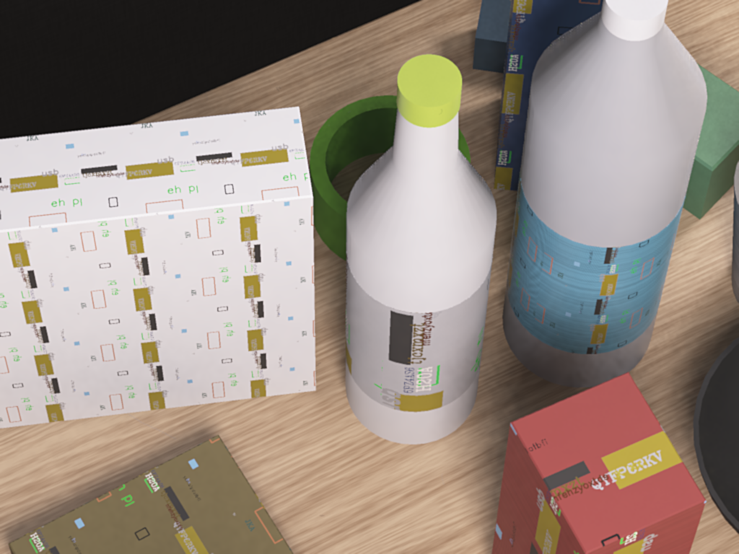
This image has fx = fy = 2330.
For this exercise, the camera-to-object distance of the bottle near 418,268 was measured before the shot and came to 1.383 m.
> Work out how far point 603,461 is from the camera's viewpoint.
1.329 m.
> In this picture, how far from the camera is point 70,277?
1.424 m.
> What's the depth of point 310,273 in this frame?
1.461 m.
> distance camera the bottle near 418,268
1.383 m.
